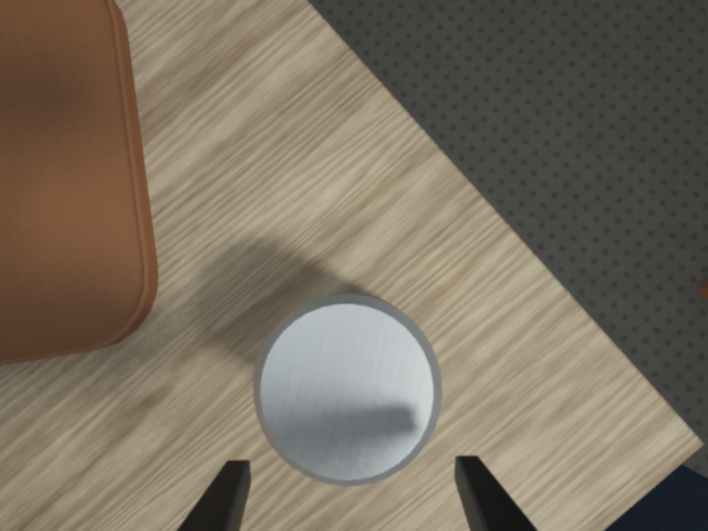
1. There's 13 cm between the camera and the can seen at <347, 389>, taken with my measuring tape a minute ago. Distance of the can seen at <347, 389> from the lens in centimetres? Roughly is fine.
13
